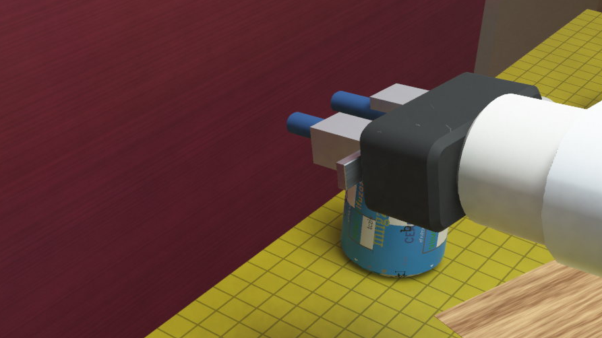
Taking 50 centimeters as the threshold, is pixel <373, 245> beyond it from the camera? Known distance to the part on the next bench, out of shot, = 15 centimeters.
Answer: yes
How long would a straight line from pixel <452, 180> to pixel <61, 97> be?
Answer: 34.4 centimeters
